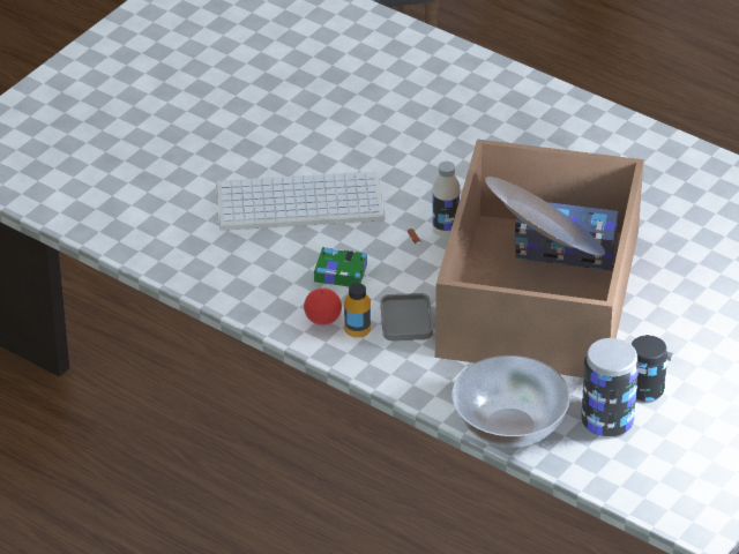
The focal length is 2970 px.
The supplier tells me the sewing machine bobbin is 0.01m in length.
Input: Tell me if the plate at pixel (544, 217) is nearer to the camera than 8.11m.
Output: yep
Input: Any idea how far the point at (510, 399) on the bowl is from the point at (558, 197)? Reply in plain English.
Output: Just about 0.48m.
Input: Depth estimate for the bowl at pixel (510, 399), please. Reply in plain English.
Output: It's roughly 5.02m from the lens.
